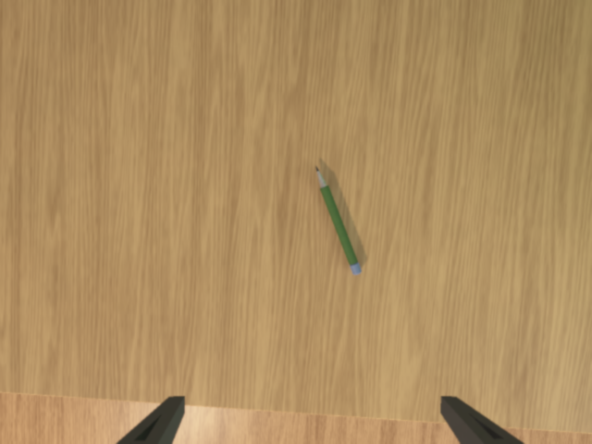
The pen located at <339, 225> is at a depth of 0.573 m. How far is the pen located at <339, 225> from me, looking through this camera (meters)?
0.573 m
